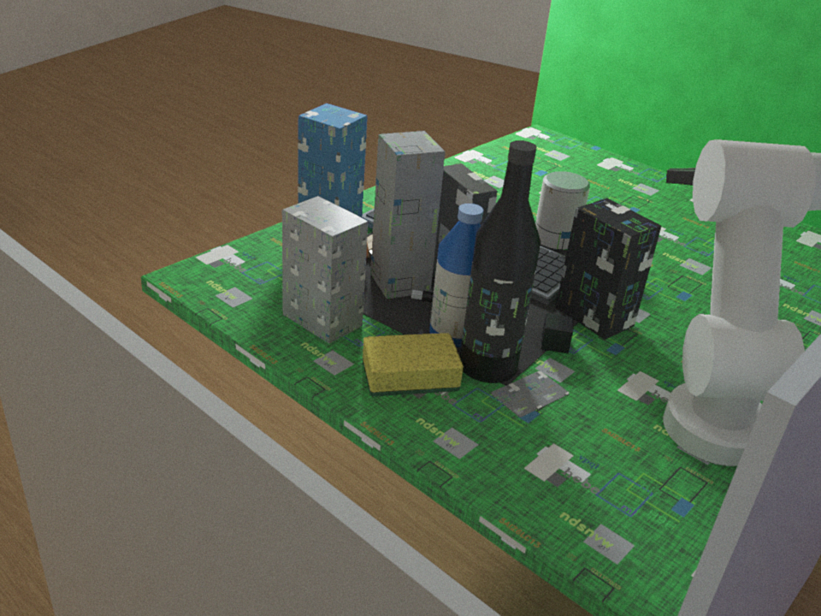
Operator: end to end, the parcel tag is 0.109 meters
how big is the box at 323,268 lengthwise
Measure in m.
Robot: 0.182 meters.
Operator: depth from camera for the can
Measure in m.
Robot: 1.301 meters.
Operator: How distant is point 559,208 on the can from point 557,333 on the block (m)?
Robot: 0.283 meters.
